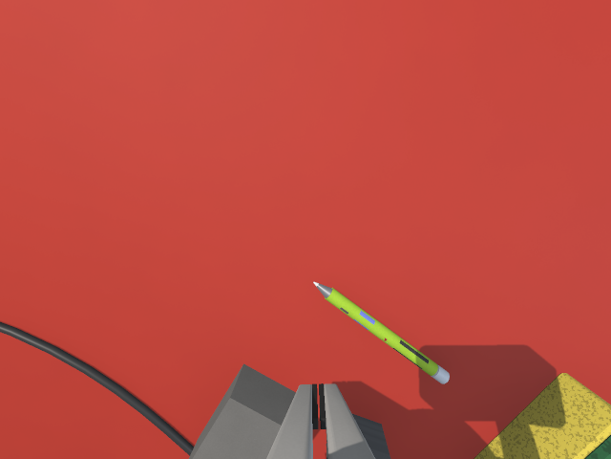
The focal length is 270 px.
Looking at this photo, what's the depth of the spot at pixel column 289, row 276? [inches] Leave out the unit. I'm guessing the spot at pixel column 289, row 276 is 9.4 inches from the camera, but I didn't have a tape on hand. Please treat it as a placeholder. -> 6
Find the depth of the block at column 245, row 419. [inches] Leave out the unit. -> 5.5
